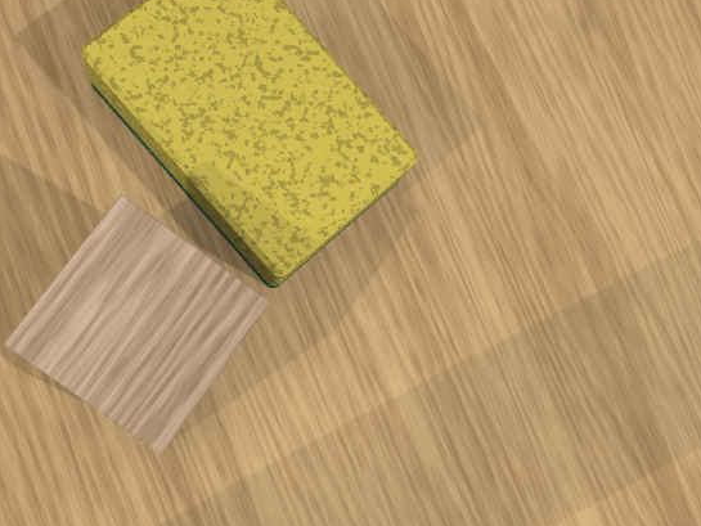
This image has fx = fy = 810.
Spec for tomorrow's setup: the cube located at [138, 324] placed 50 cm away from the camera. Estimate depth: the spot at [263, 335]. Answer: about 28 cm
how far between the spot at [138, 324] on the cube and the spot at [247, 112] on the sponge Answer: about 8 cm
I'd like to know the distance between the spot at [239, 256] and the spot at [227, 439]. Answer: about 6 cm
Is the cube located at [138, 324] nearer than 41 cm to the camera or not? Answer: yep
